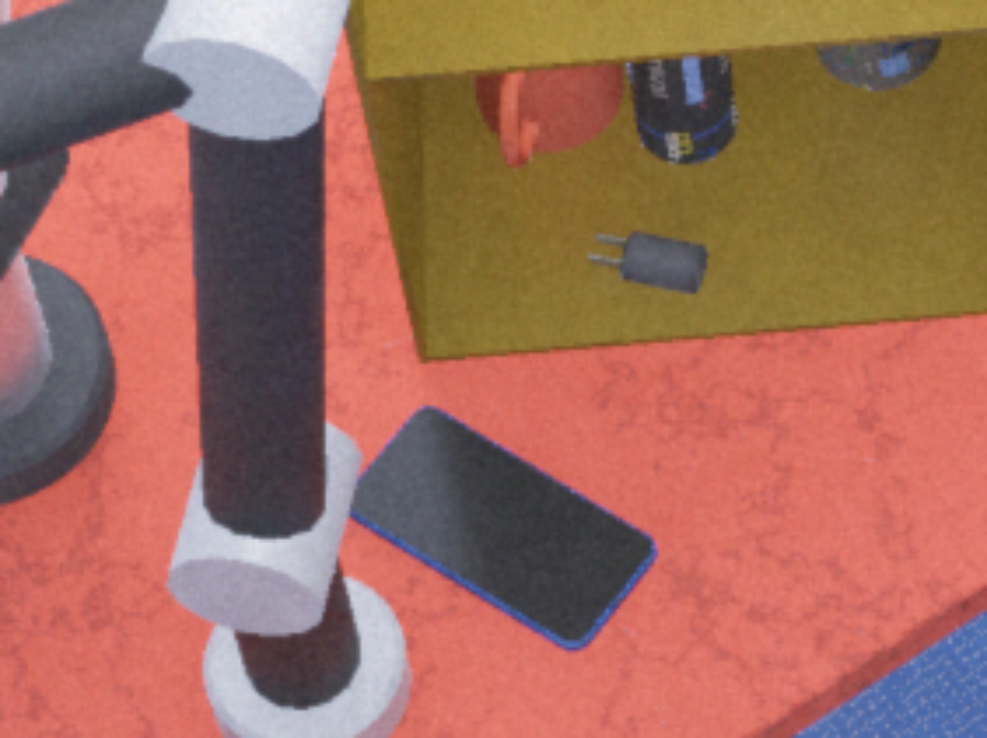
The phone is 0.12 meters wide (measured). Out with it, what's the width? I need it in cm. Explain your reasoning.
Physical size = 12.0 cm (given)
So the width is 12.0 cm.
